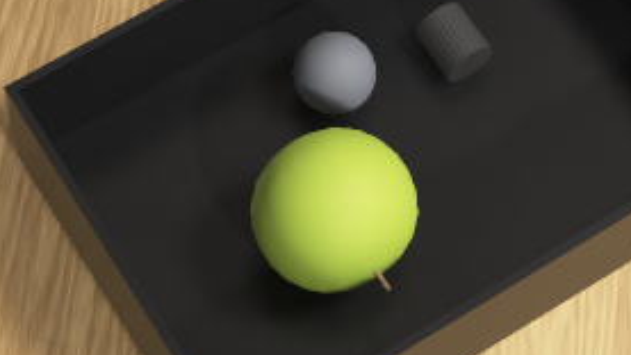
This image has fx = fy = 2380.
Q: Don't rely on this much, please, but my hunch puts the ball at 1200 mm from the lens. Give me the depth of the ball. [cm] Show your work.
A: Actual span ≈ 3.8 cm
Opposite edges: (294, 72), (374, 72)
Apparent span = 374 - 294 = 80 px
Distance = focal length × actual span / apparent span = 2380 × 3.8 / 80 = 113.0 cm
